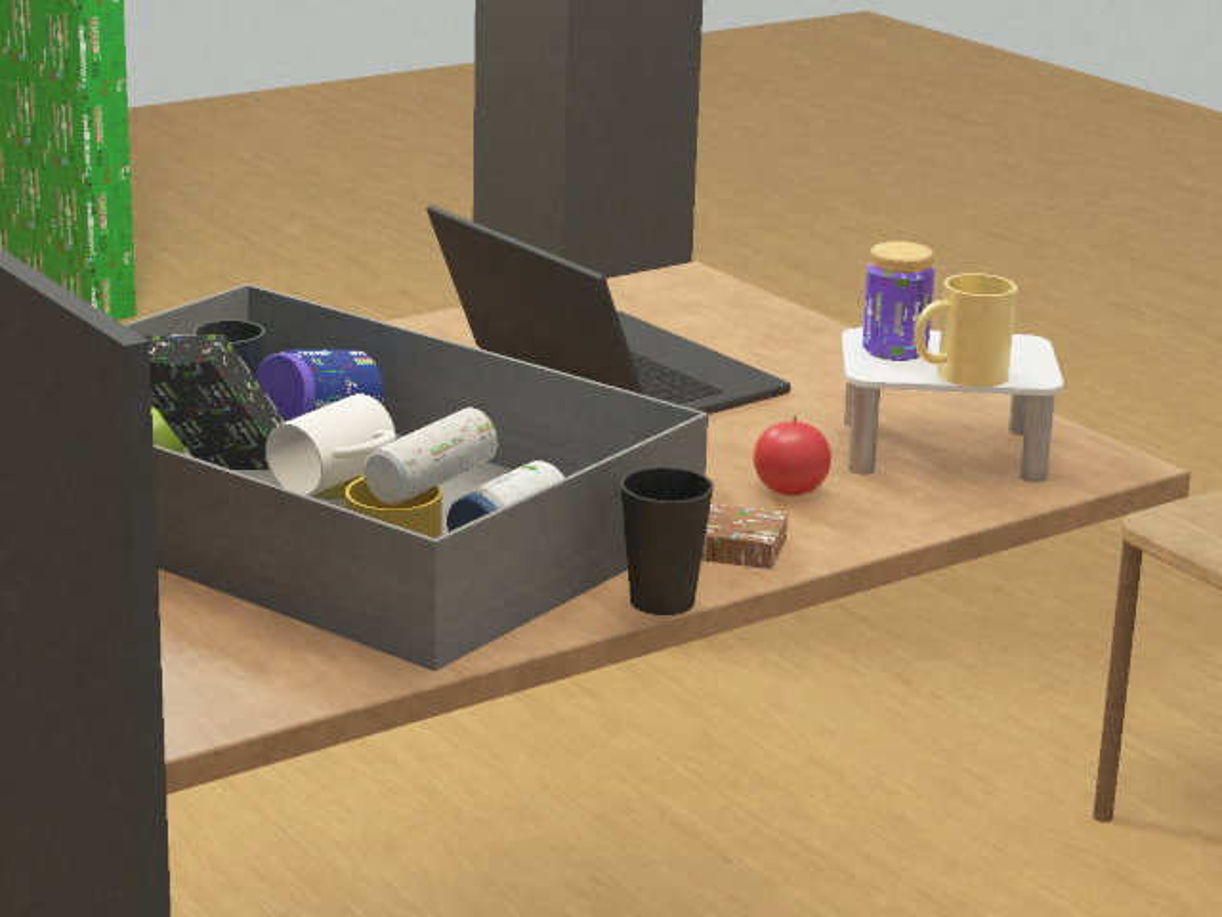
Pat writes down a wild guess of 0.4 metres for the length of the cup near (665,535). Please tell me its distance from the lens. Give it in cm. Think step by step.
Physical size: about 13.2 cm
Edge pixels: (667, 469), (667, 614)
Size in the image = 614 - 469 = 145 px
Focal length: about 2640 px
Distance from the camera = focal length * physical size / size in the image = 2640 * 13.2 / 145 = 240.3 cm
